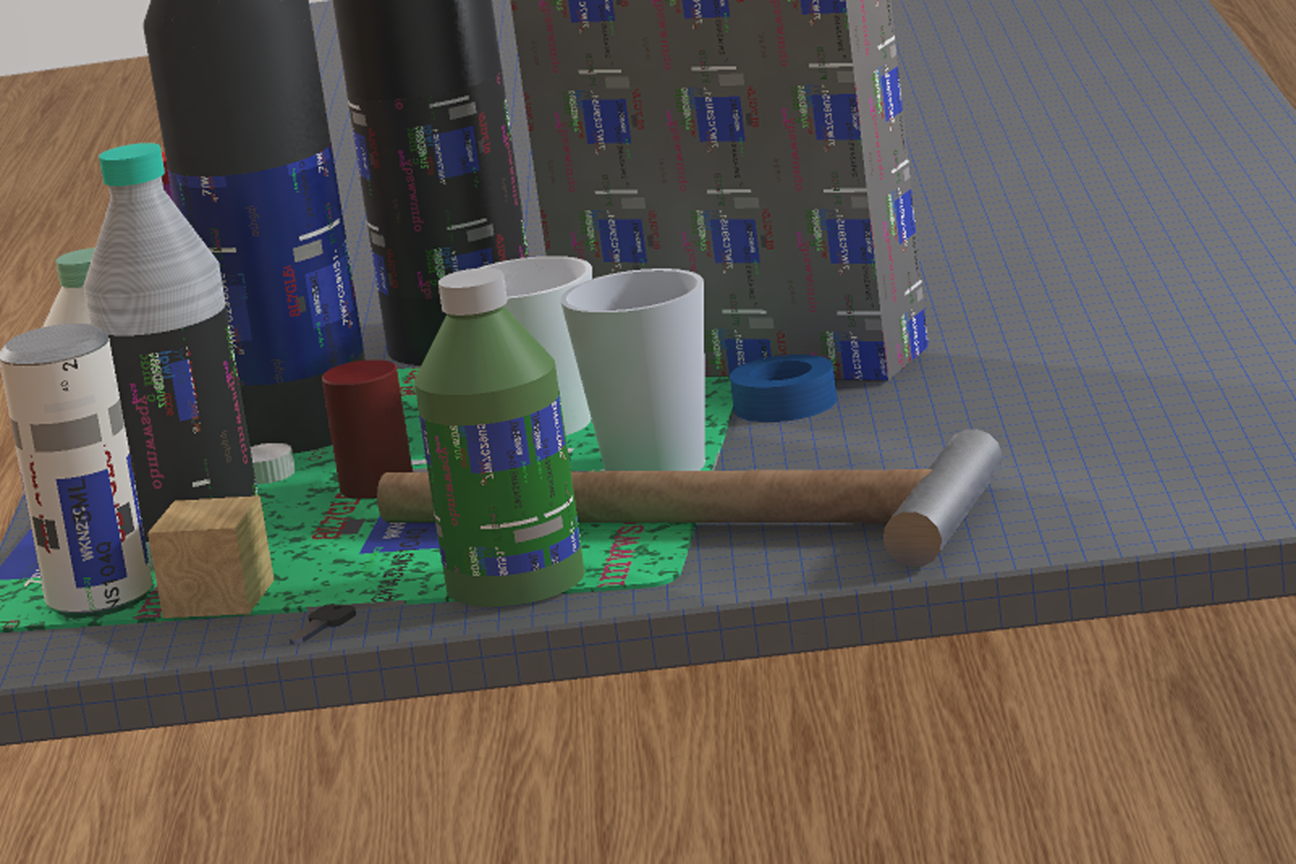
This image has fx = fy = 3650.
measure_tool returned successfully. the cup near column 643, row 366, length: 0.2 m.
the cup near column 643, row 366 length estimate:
0.2 m
